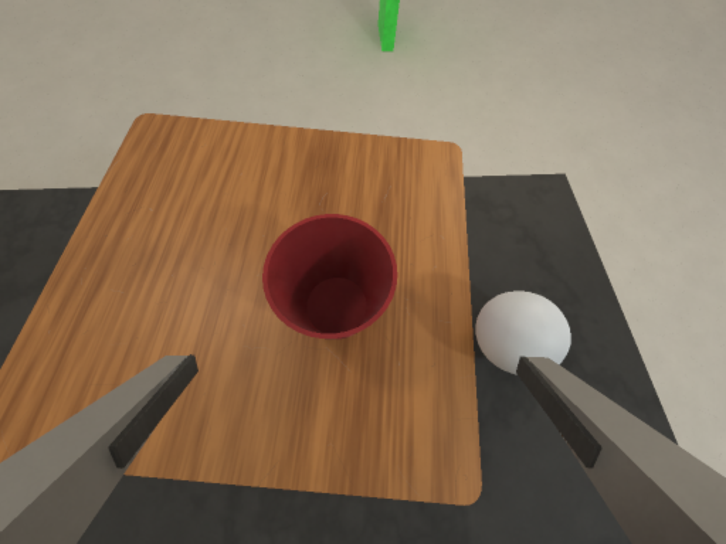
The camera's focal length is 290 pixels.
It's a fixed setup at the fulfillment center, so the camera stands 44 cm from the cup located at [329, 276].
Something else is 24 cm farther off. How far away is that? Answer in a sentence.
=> That would be 68 cm.
